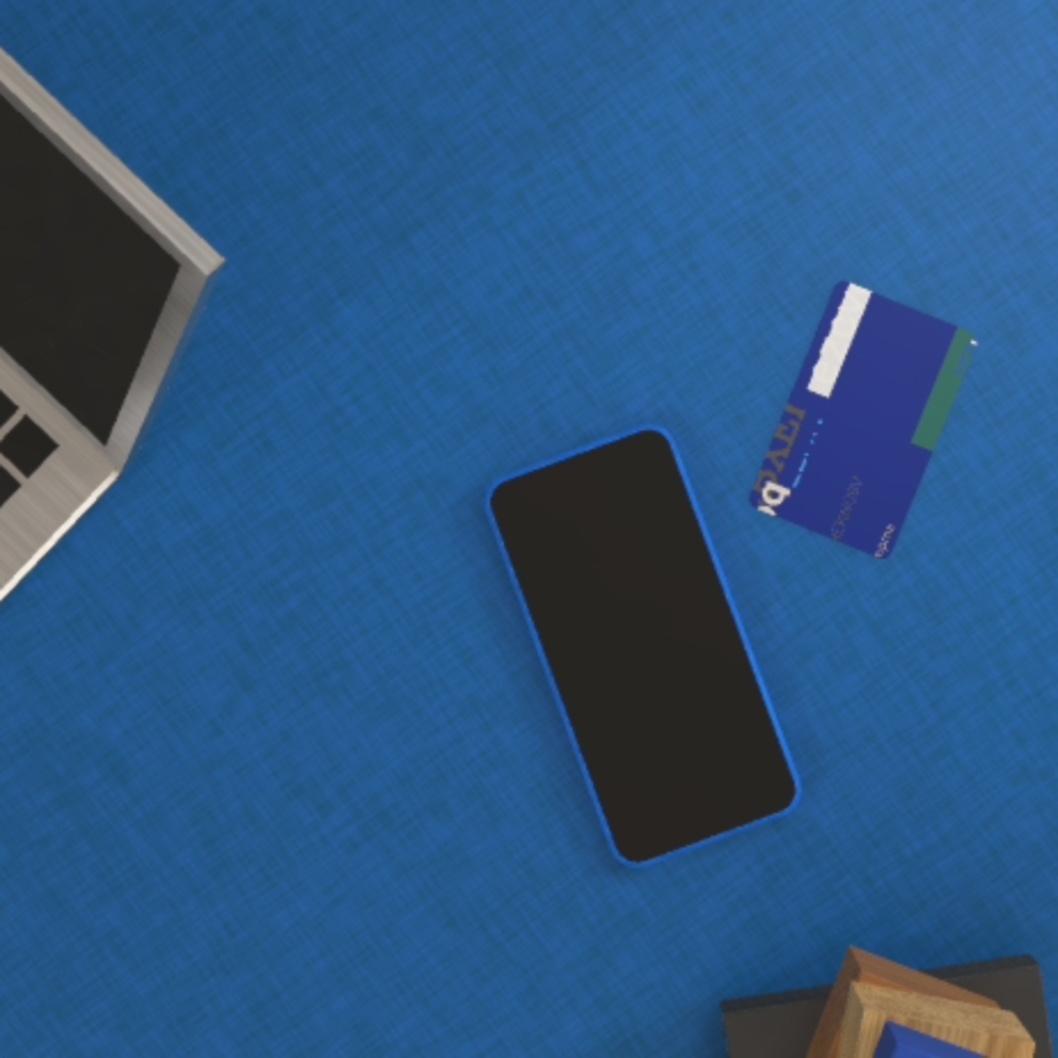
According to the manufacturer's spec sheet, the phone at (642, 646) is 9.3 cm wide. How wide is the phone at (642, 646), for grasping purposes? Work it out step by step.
Physical size: about 9.3 cm (as stated)
No estimate is needed, so the answer is 9.3 cm.
